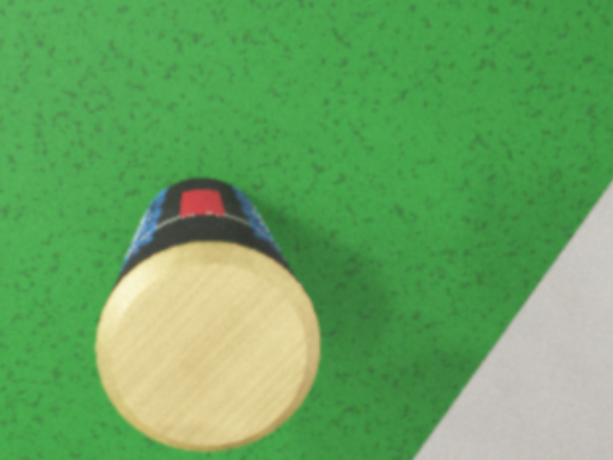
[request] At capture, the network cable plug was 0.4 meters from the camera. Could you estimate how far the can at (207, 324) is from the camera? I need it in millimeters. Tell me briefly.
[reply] Maybe 137 mm.
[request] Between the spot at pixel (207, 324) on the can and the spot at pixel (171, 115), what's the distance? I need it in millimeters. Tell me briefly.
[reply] That's roughly 141 mm.
